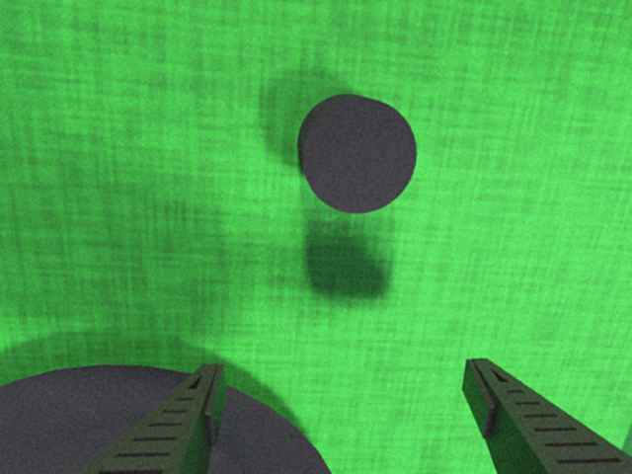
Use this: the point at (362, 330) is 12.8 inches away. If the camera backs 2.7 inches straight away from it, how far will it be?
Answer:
15.5 inches
